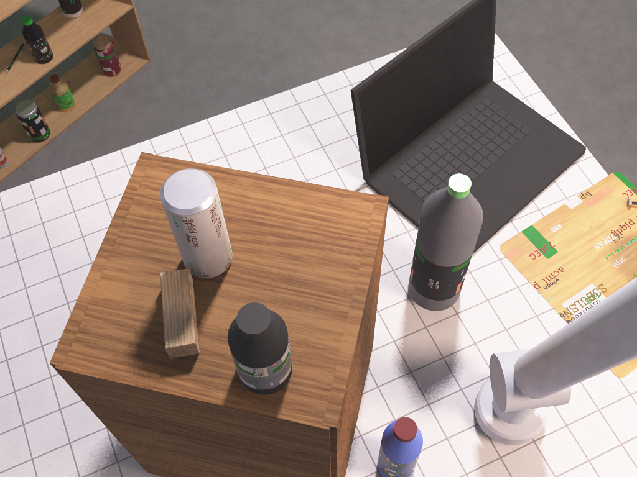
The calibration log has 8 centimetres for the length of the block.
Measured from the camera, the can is 64 centimetres away.
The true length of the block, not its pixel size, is 8 centimetres.
